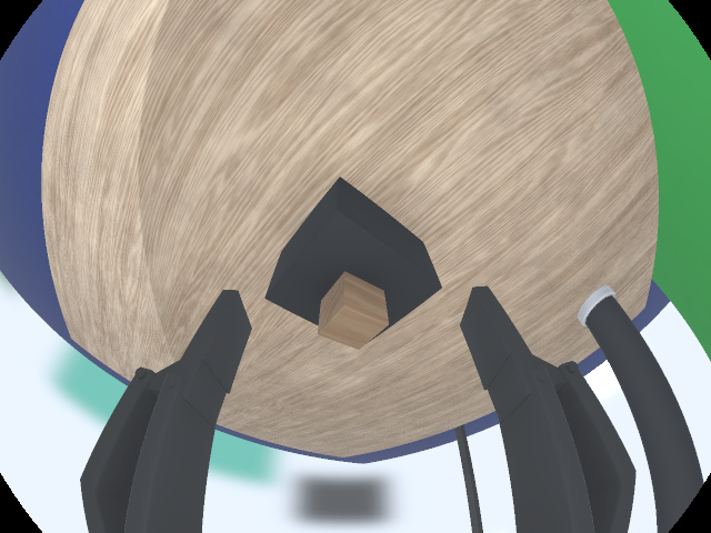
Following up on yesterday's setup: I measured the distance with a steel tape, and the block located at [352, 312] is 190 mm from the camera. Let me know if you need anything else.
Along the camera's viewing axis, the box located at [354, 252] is 208 mm out.
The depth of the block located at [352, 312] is 190 mm.
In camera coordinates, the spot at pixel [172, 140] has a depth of 210 mm.
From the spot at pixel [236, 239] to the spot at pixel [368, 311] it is 198 mm.
